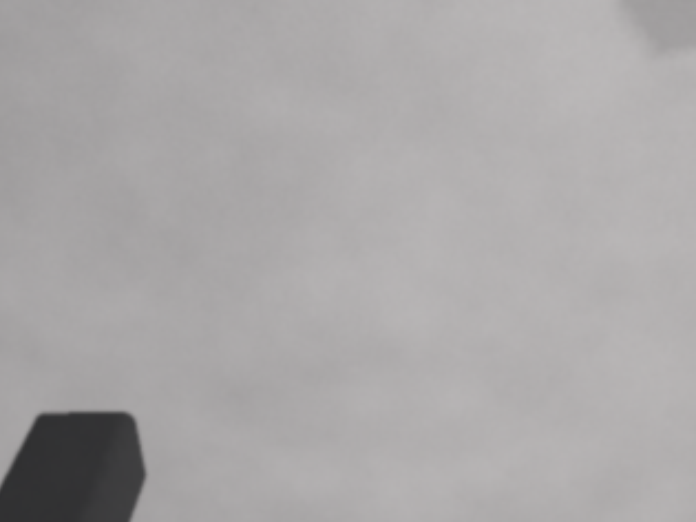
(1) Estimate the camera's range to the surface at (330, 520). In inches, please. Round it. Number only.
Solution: 12
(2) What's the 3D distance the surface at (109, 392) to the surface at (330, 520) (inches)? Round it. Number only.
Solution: 3
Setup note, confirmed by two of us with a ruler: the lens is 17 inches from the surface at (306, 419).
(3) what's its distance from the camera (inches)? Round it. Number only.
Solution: 17
